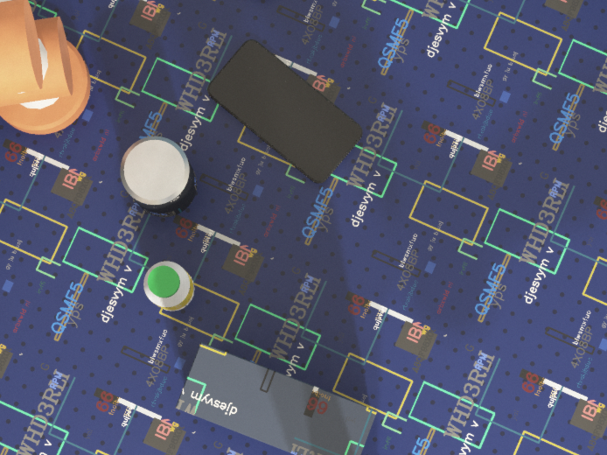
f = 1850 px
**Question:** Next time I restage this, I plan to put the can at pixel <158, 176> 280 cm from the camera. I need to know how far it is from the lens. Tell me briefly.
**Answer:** Somewhere near 176 cm.

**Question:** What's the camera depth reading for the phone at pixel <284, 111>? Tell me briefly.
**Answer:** About 188 cm.

